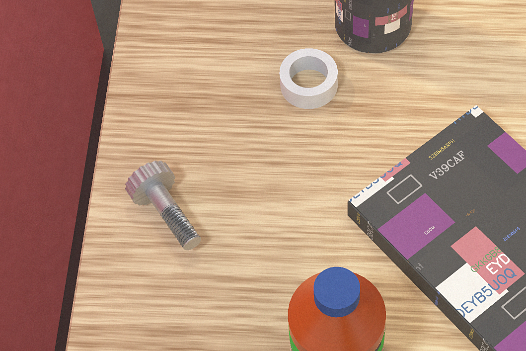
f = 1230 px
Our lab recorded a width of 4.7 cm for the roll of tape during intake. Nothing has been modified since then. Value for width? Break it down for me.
Real size = 4.7 cm (given)
There's nothing to calculate: the width is 4.7 cm.
